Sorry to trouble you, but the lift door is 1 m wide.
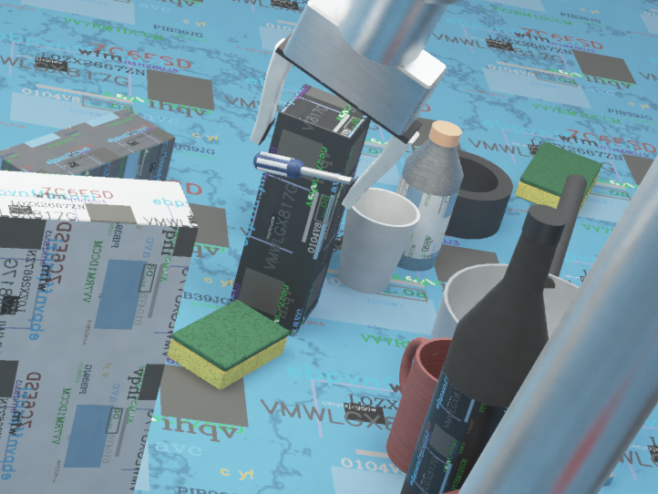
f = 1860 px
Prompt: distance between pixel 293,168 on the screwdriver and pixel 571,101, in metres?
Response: 0.974

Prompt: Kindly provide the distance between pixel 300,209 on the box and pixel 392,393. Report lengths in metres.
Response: 0.186

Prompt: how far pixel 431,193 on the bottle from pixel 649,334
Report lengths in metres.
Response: 0.714

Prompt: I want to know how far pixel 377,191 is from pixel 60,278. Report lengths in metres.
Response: 0.62

